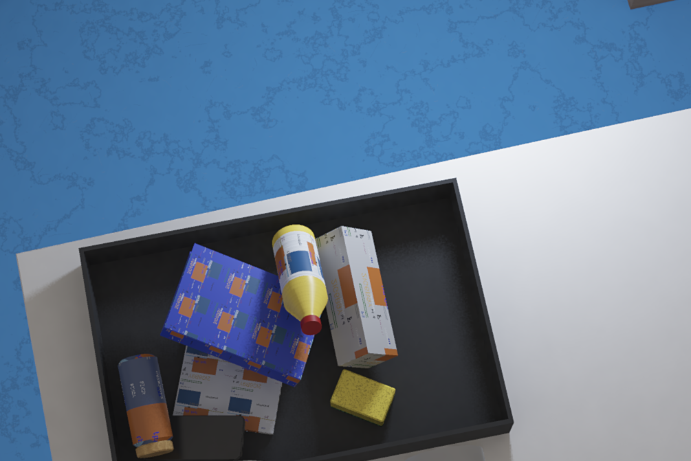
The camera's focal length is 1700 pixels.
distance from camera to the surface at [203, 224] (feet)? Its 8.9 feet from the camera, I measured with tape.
8.9

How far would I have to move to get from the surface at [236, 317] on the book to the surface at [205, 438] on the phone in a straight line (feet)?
0.6

